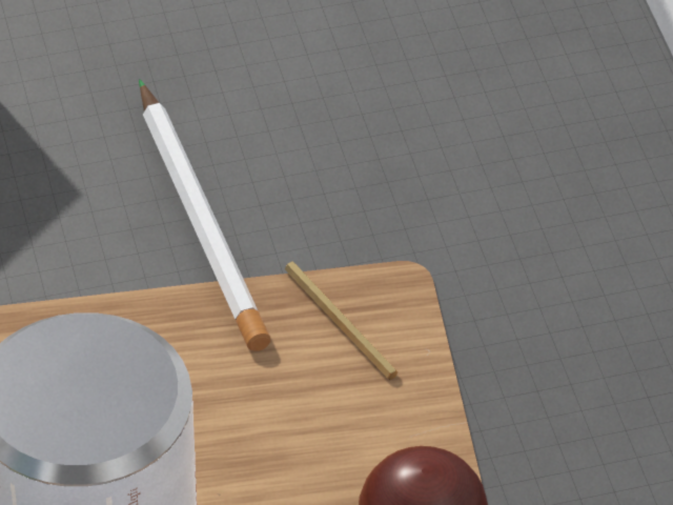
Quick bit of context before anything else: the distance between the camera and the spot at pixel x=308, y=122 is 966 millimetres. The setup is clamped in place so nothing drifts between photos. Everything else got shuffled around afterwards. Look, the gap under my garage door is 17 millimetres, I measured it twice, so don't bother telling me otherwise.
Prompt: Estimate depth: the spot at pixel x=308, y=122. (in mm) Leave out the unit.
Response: 966

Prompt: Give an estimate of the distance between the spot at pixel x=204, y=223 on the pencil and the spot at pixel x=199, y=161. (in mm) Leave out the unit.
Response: 36

